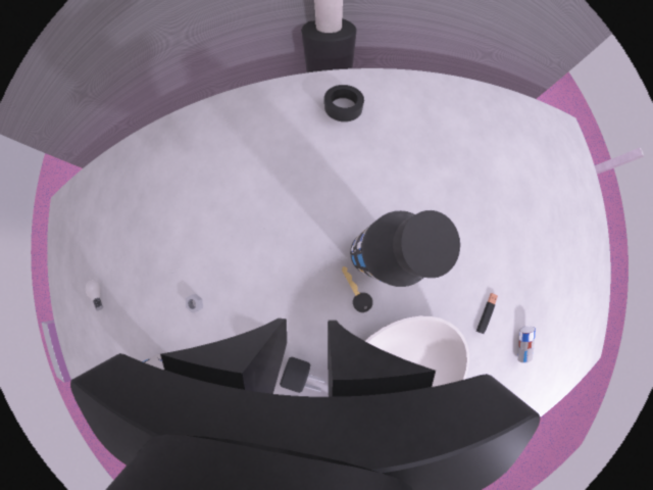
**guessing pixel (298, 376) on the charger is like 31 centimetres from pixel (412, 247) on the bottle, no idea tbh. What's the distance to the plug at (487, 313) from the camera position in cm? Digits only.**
21.4

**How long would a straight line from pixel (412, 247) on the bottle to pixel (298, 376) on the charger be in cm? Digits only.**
17.3

